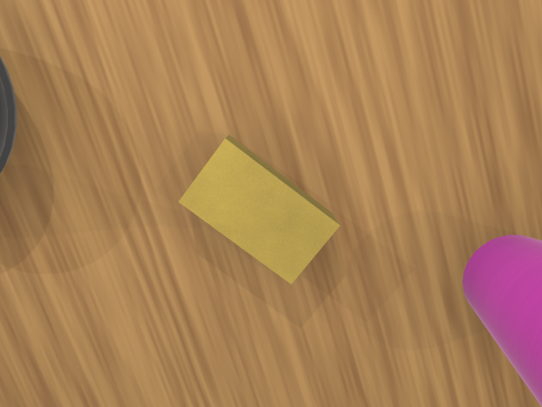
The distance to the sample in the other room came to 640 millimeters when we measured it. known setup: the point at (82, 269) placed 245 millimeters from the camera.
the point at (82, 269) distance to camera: 245 millimeters.
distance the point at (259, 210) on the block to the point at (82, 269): 105 millimeters.
